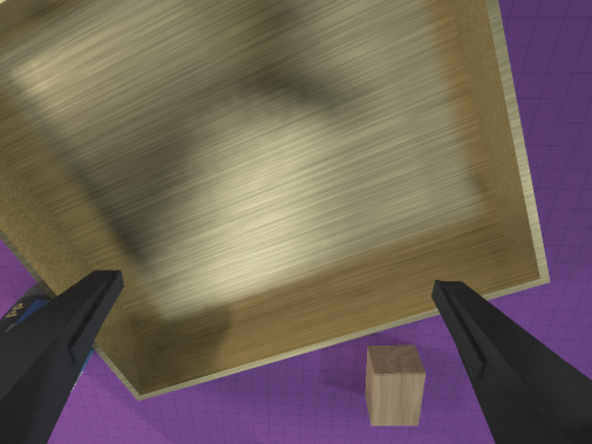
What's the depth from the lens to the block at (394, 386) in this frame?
27.9 cm

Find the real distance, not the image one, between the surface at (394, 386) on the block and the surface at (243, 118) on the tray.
20.5 cm

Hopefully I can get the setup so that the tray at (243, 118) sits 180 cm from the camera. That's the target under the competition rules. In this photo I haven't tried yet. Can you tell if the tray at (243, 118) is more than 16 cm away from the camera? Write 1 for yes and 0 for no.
1

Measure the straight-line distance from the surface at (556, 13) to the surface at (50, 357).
24.6 cm

